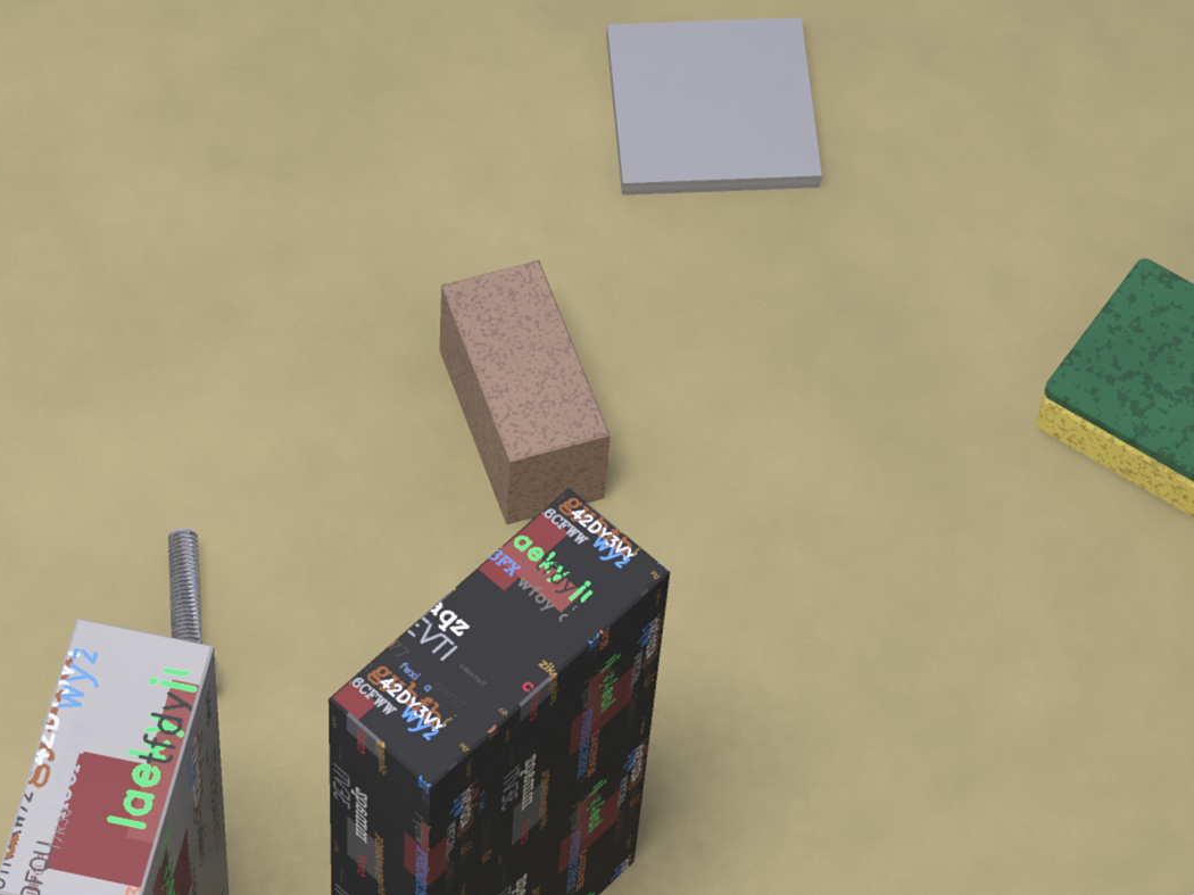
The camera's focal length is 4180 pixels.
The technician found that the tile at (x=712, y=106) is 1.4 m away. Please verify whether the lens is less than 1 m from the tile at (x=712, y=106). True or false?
False

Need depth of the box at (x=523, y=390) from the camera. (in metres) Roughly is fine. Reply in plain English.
1.3 m.

